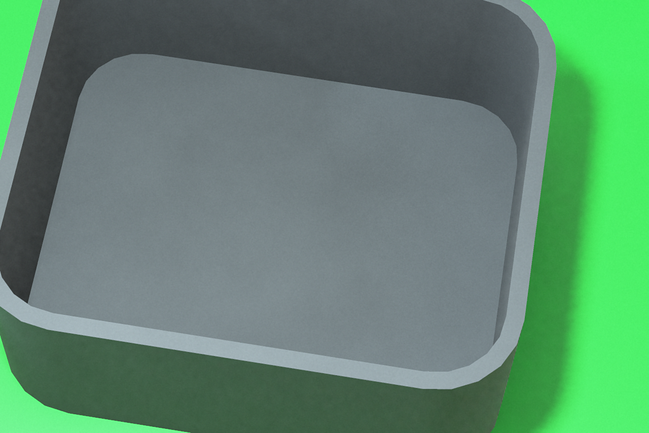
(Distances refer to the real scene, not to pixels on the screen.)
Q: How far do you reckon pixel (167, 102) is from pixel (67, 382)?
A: 0.133 m.
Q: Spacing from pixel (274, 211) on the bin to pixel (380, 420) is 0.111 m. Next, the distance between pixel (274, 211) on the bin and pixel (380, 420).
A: 0.111 m.
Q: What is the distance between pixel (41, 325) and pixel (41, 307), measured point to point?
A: 0.082 m.
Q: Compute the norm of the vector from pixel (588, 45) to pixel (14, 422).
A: 0.267 m.
